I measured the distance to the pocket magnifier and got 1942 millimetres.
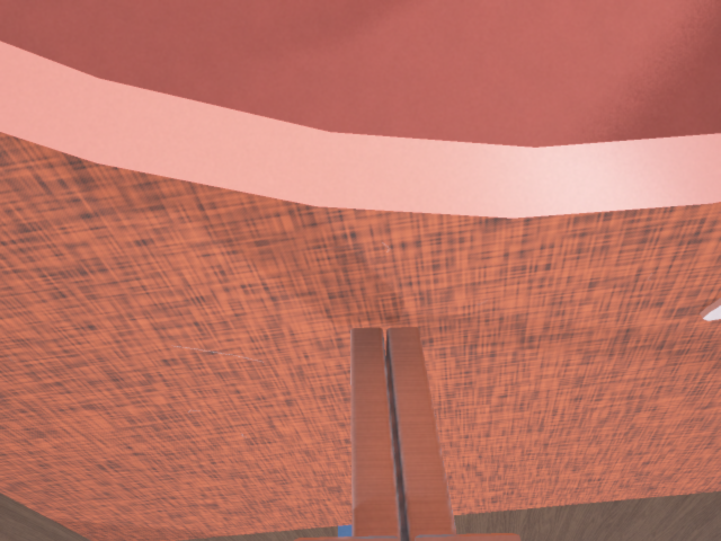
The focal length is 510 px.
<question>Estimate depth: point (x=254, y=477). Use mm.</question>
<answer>Roughly 248 millimetres.</answer>
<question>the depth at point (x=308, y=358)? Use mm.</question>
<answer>Roughly 174 millimetres.</answer>
